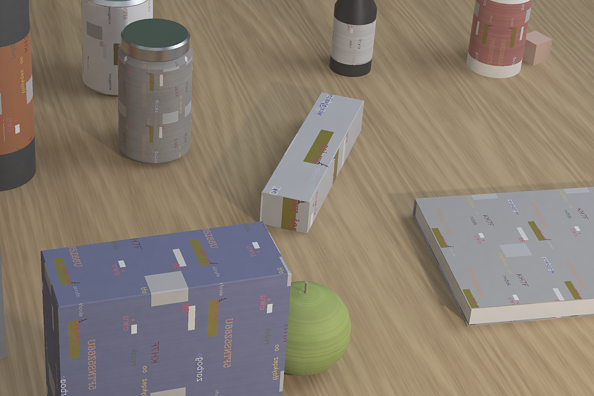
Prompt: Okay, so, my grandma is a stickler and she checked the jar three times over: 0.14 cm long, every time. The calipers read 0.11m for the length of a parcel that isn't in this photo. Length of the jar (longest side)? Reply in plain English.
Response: 0.14 cm can't be right. It looks like about 0.14m.

